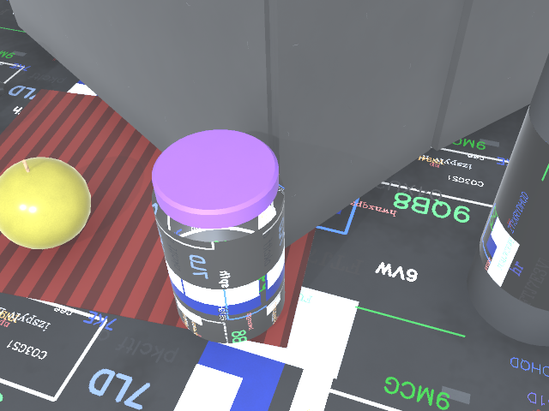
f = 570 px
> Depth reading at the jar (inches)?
12.3
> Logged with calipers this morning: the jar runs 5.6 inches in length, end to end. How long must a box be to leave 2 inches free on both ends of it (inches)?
9.6
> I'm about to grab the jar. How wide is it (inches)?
2.9
